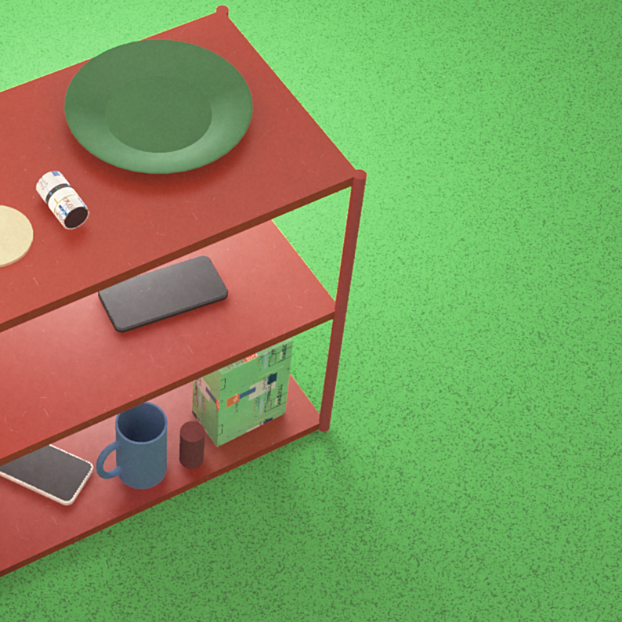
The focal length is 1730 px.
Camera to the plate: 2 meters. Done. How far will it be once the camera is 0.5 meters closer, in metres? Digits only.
1.5
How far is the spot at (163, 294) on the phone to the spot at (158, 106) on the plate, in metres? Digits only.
0.26
